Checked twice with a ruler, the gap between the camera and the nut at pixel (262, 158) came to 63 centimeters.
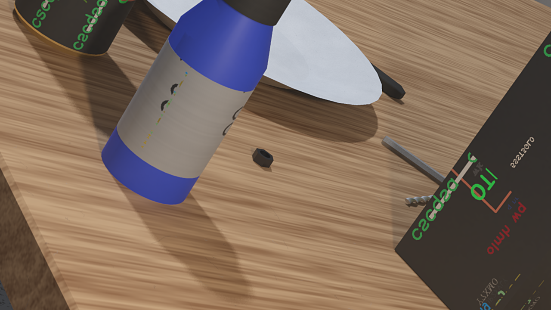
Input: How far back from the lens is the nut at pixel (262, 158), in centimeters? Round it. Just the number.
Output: 63
